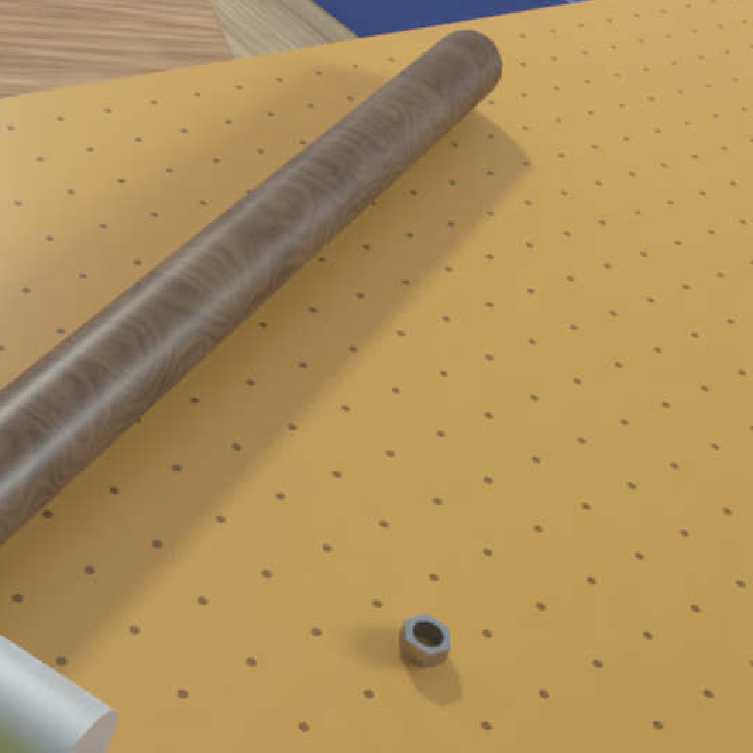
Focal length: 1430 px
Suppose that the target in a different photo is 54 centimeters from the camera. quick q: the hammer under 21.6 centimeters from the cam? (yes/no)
No
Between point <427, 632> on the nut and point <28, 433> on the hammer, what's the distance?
About 9.4 centimeters
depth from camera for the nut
About 30.4 centimeters
